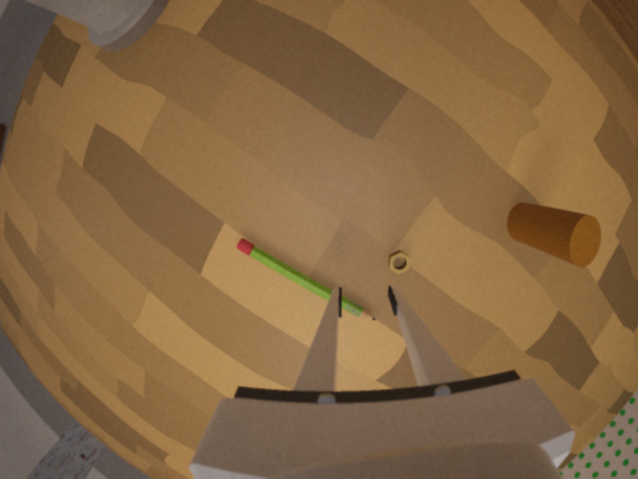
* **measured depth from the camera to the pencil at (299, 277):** 17.7 cm
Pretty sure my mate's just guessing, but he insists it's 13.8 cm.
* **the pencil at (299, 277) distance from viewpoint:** 17.7 cm
